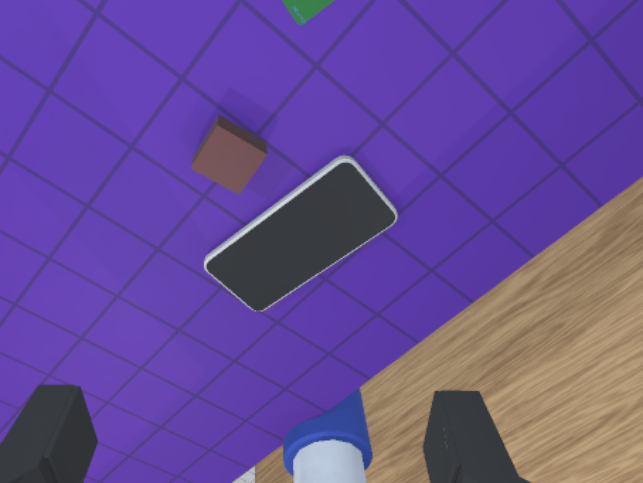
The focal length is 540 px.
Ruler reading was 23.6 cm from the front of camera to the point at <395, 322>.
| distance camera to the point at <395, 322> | 23.6 cm |
